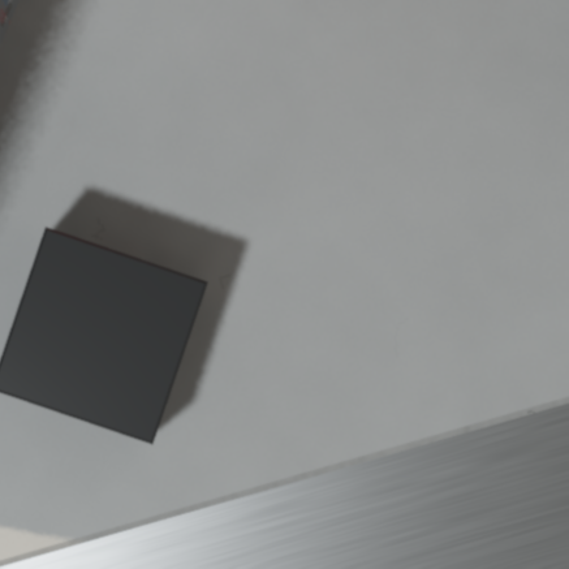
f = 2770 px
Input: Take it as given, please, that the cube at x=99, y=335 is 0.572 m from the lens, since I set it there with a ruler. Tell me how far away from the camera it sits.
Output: It's 0.572 m.
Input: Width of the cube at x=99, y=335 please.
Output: 0.035 m
